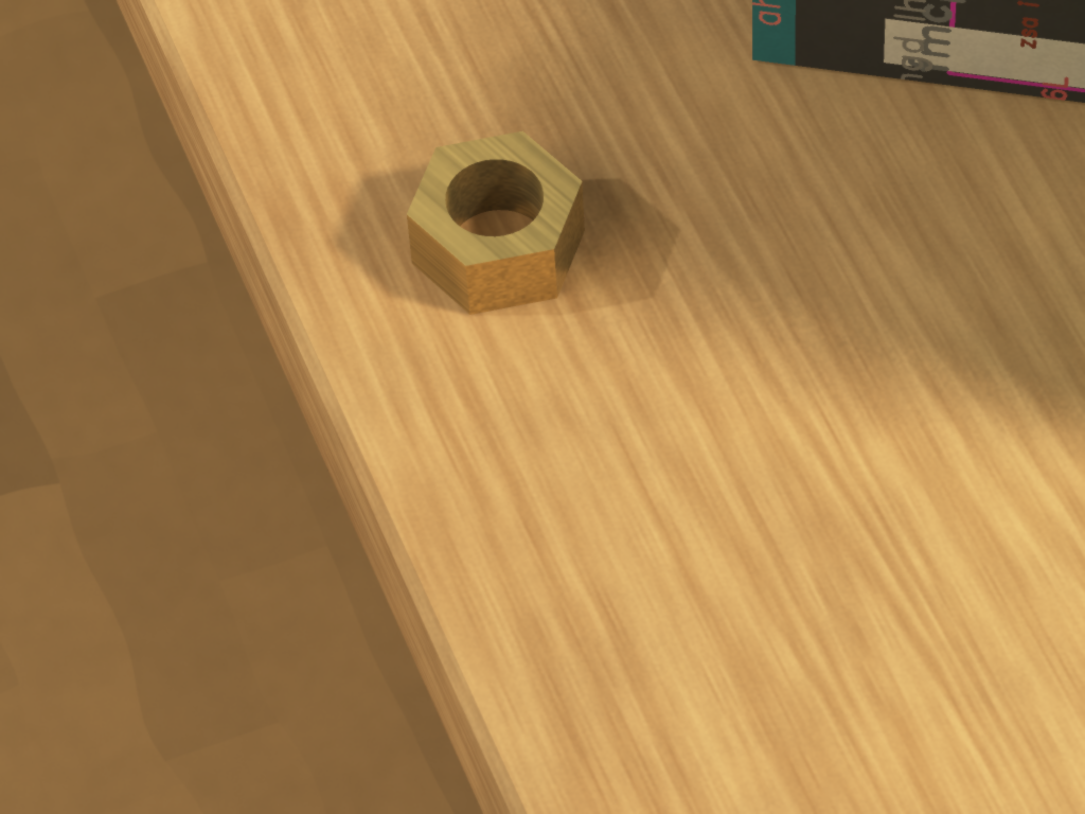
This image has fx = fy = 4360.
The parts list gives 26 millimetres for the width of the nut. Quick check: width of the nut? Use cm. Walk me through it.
Actual size = 2.6 cm (your figure)
So the width is 2.6 cm.
